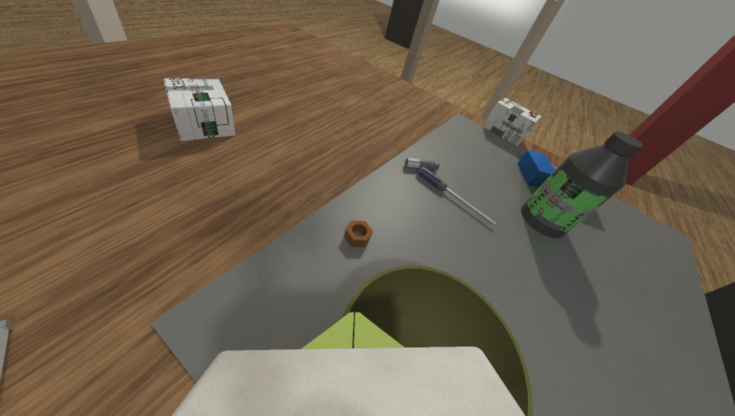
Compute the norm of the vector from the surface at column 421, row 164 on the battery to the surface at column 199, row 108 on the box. 29.4 cm.
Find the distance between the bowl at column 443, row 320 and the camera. 23.8 cm.
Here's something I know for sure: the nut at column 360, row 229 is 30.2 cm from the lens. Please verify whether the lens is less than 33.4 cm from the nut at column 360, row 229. Yes.
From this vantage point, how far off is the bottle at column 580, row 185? 31.9 cm.
